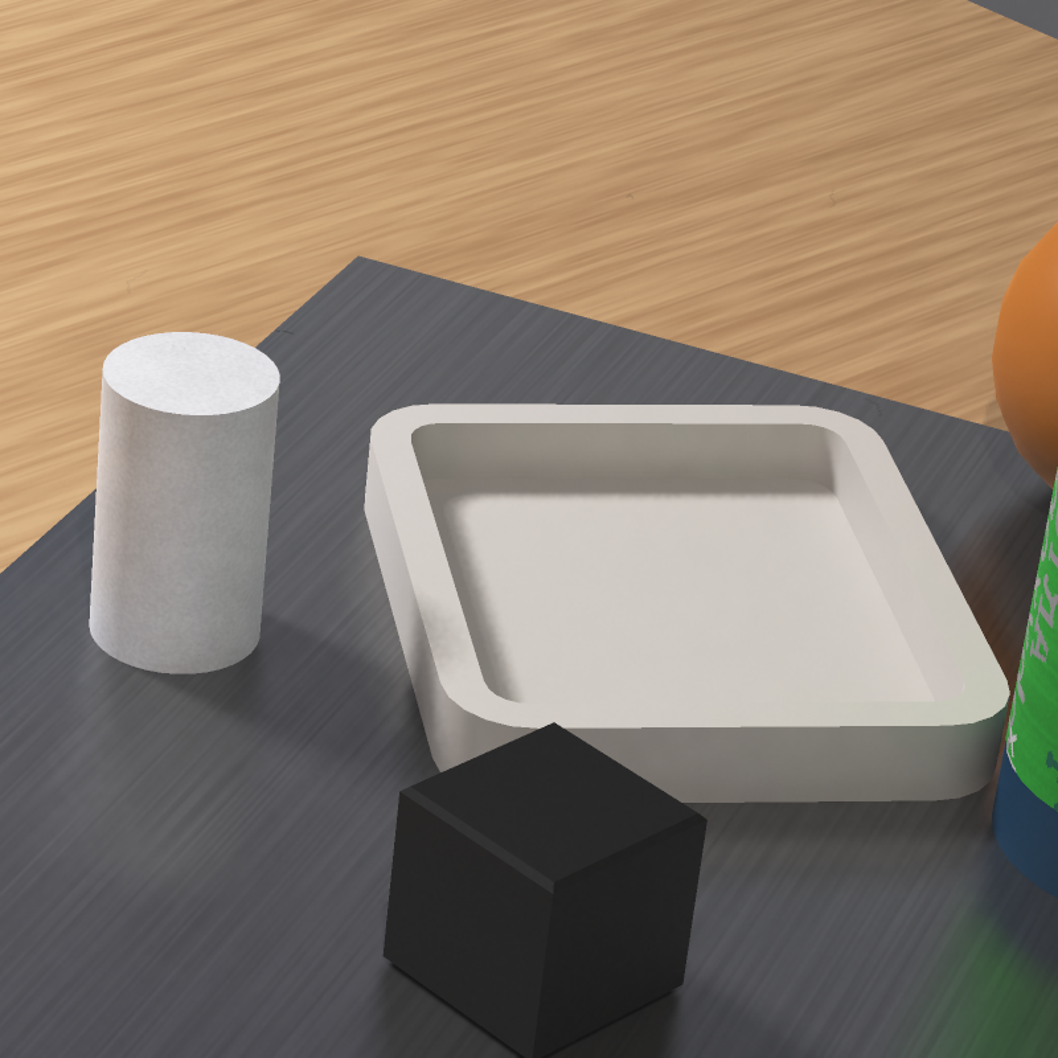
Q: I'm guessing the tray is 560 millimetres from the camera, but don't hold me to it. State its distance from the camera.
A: approximately 698 millimetres
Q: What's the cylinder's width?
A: approximately 29 millimetres
